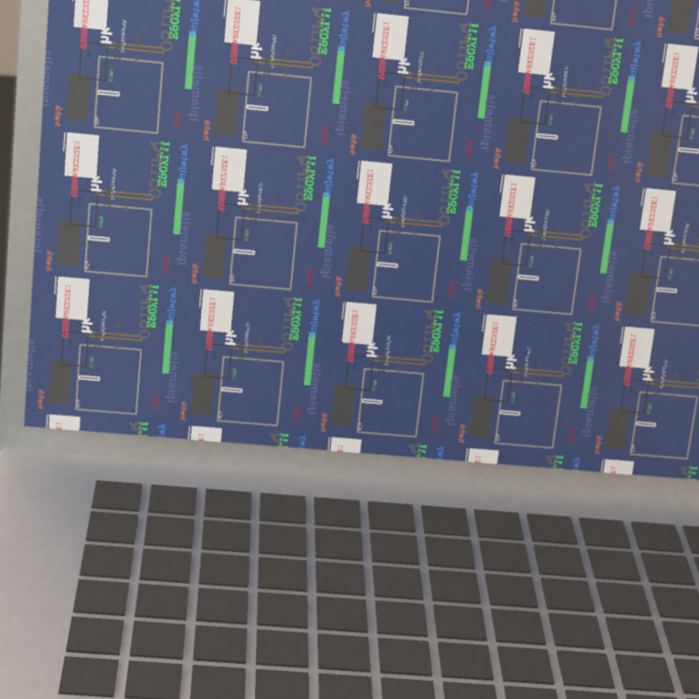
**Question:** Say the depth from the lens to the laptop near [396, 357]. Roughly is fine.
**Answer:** 24 inches.

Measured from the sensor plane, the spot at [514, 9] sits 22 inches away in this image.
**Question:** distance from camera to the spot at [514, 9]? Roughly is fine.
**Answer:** 22 inches.

